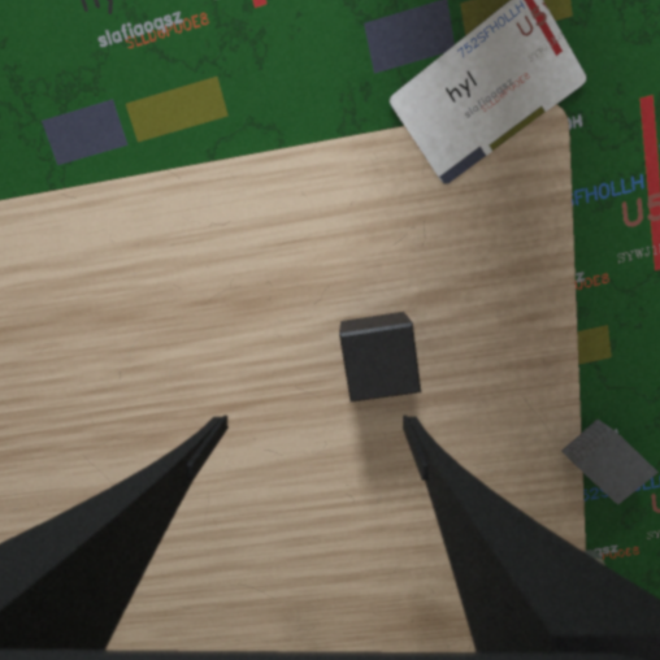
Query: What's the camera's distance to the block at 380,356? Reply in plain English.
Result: Roughly 19.2 centimetres from the viewpoint.
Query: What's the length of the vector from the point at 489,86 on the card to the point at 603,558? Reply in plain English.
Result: About 29.8 centimetres, straight-line.
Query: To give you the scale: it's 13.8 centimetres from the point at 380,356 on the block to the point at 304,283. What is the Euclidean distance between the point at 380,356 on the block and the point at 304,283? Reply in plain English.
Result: 13.8 centimetres
